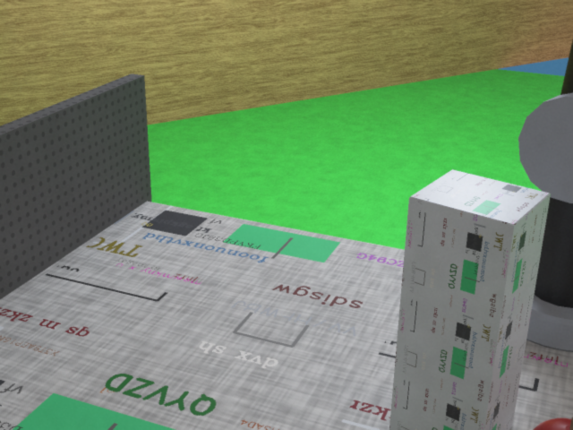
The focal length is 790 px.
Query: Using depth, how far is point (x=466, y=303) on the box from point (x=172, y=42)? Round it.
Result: Roughly 128 inches.
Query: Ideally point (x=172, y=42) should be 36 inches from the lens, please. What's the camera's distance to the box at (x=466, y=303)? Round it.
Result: Roughly 22 inches.
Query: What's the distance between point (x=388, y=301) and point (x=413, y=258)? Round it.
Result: Roughly 11 inches.
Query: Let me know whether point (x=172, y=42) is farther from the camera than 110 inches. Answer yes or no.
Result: Yes.
